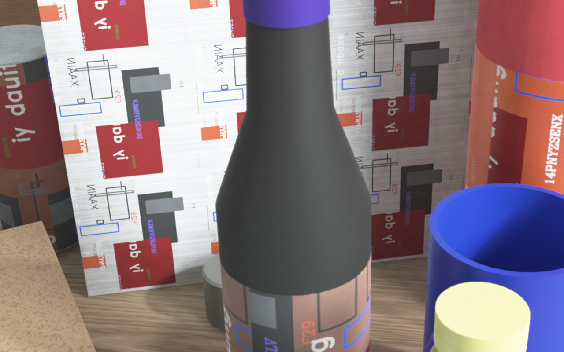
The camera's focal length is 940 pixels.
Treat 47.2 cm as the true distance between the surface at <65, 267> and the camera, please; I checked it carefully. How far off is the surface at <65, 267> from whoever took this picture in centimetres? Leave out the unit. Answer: 47.2
